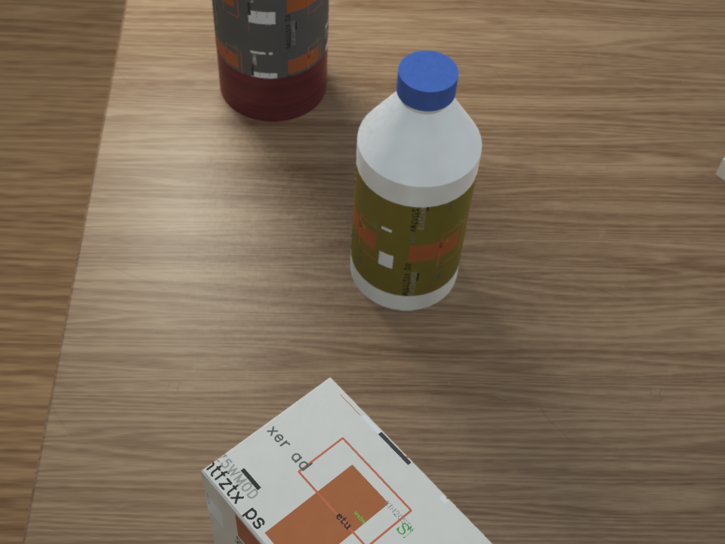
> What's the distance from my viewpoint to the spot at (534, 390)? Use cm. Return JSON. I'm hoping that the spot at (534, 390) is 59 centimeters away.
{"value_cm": 58.7}
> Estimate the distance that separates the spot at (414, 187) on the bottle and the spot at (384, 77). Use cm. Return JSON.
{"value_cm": 23.1}
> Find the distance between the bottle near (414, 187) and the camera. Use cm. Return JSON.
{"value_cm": 52.7}
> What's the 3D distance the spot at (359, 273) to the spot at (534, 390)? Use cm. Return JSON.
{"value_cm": 12.2}
